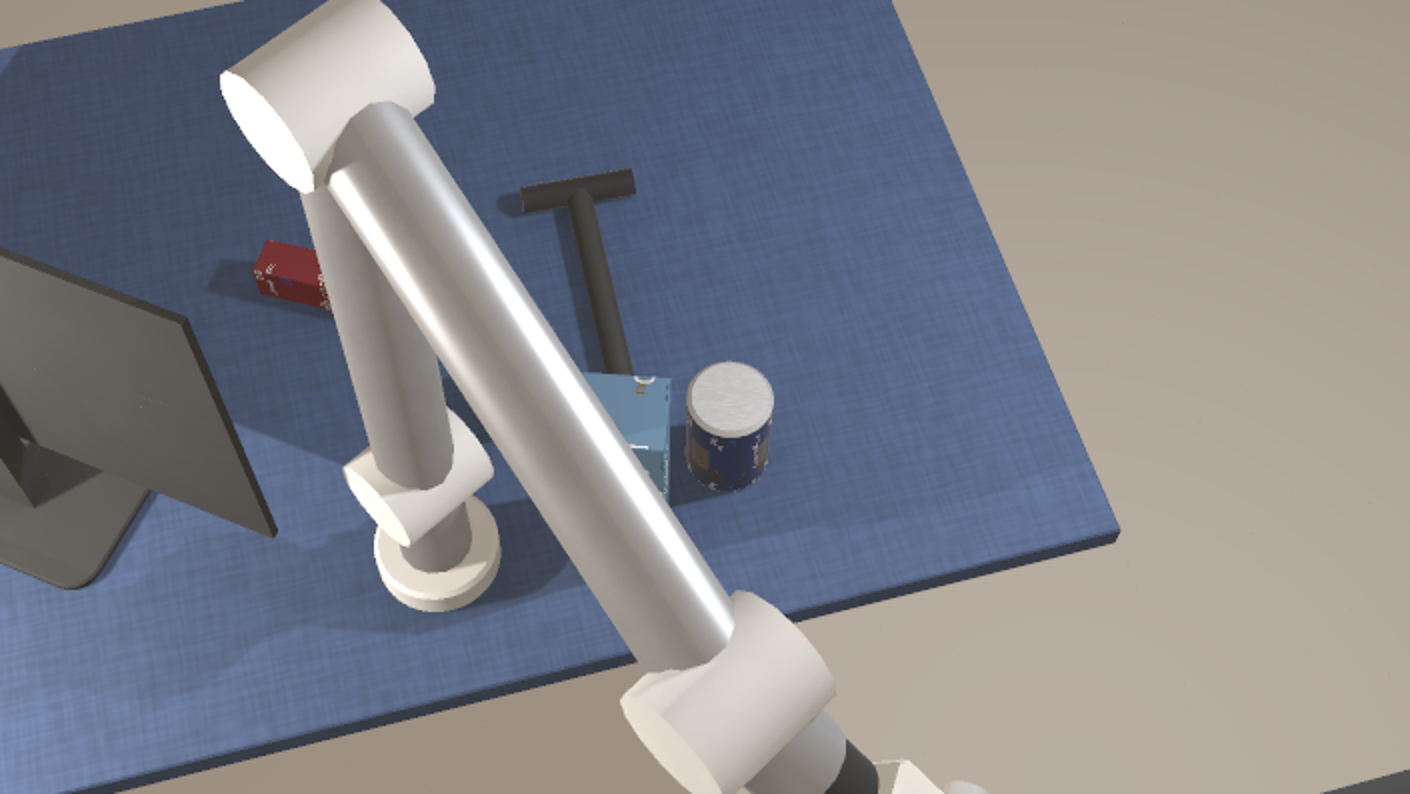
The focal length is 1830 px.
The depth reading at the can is 1.53 meters.
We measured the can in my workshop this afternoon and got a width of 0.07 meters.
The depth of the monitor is 1.4 meters.
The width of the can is 0.07 meters.
